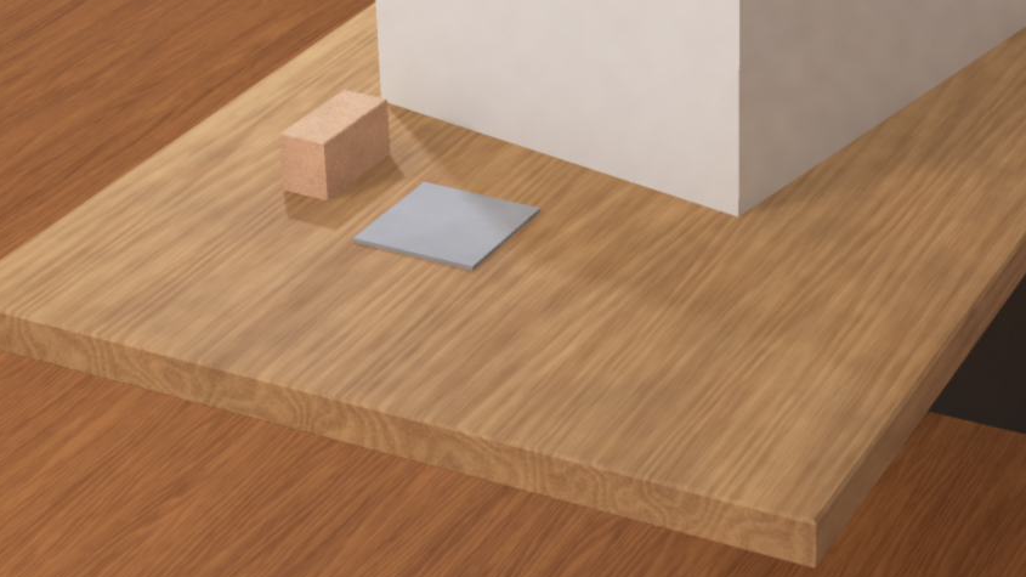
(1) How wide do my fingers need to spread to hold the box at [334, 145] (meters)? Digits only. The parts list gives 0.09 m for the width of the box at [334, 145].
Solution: 0.09
